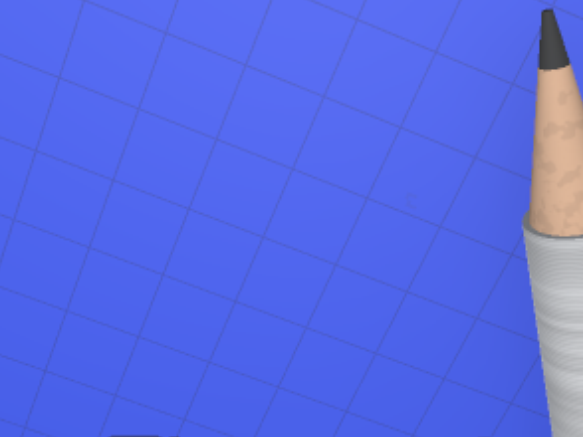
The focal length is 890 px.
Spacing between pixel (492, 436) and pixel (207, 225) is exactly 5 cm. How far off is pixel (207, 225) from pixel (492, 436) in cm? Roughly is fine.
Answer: 5 cm.
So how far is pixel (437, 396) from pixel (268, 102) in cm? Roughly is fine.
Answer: Around 5 cm.
